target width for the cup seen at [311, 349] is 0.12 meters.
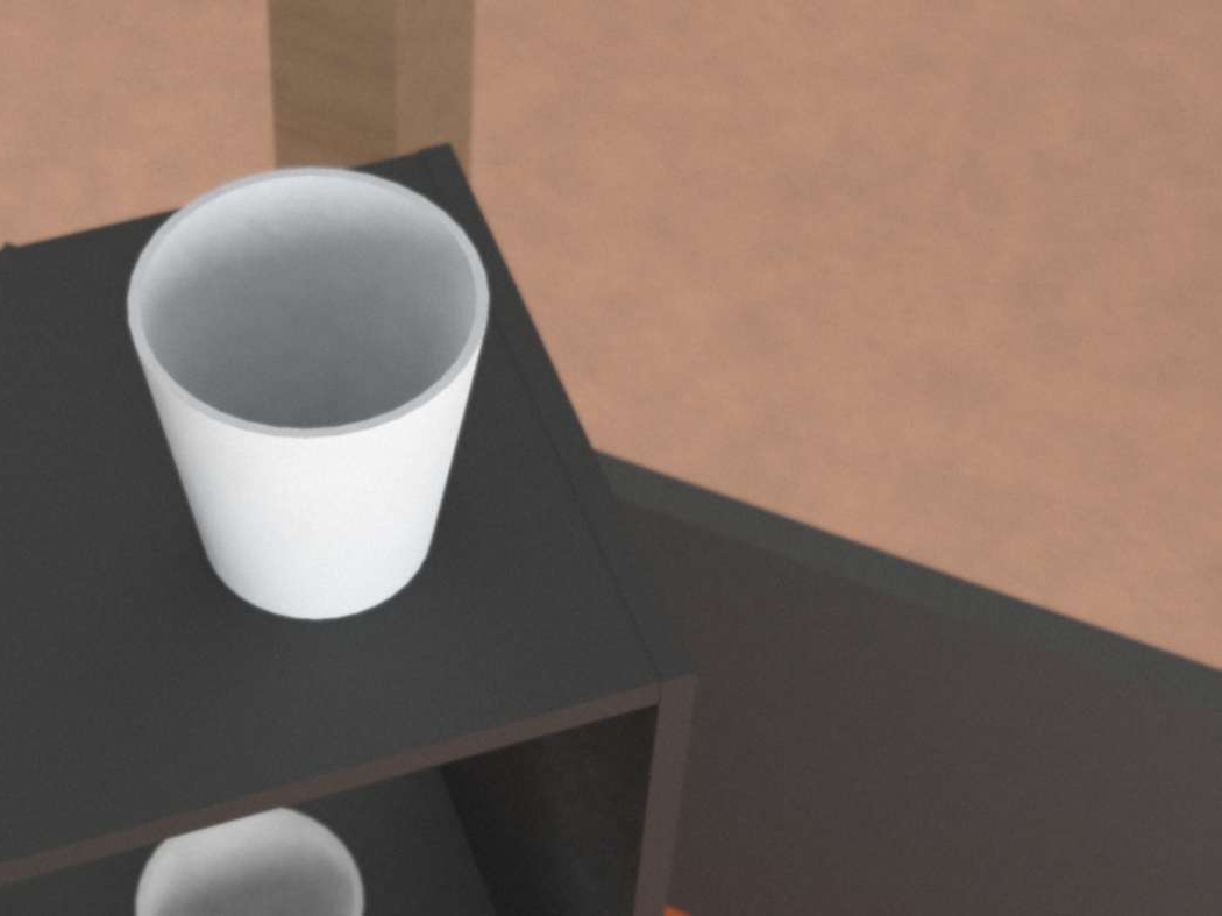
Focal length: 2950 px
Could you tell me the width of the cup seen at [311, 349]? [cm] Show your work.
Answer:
Depth ≈ 74.0 cm
Opposite edges: (167, 440), (484, 332)
Apparent size = √((484 - 167)² + (440 - 332)²) = 335 px
Real size = depth × apparent size / focal length = 74.0 × 335 / 2950 = 8.4 cm
